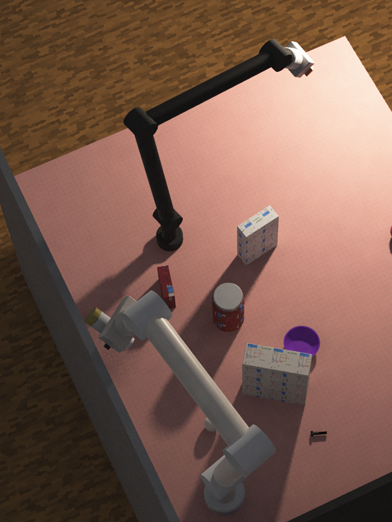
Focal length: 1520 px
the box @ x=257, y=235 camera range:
3.8 meters.
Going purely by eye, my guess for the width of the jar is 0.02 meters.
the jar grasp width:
0.08 meters.
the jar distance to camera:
3.72 meters.
